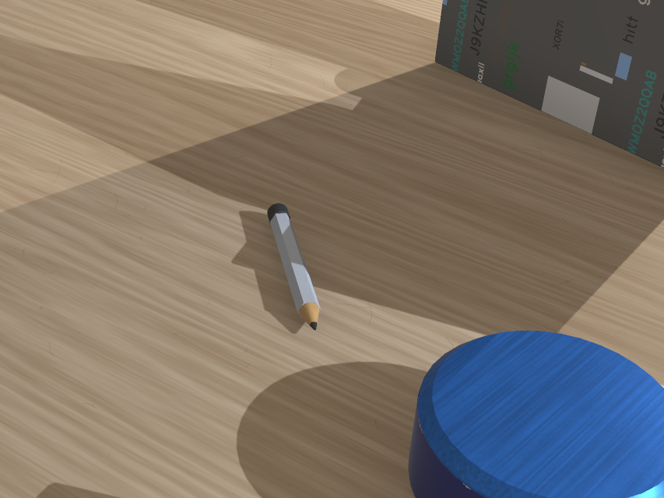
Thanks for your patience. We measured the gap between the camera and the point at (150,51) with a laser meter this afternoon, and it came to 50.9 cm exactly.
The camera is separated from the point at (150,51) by 50.9 cm.
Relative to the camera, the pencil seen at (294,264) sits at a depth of 35.1 cm.
